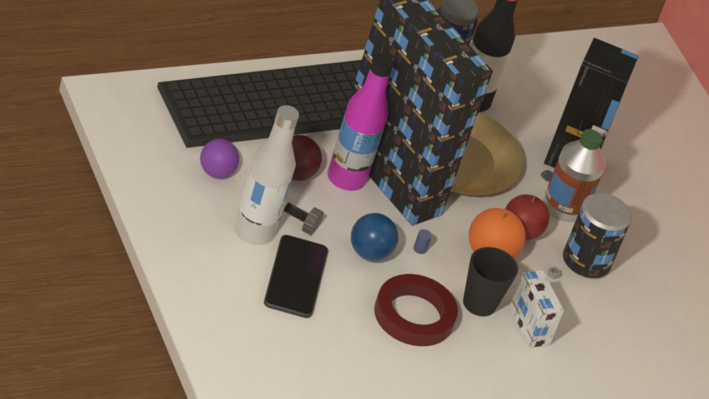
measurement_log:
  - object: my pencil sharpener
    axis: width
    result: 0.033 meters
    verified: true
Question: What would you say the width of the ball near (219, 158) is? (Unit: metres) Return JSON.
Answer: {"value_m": 0.06}

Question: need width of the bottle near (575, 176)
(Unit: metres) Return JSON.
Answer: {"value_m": 0.07}

